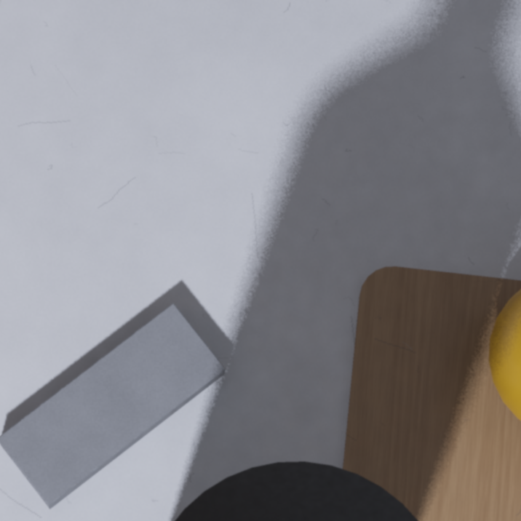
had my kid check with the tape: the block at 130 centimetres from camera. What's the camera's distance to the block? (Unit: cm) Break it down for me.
Distance from the camera ≈ 130.0 cm (from the question)
Answer: 130.0 cm
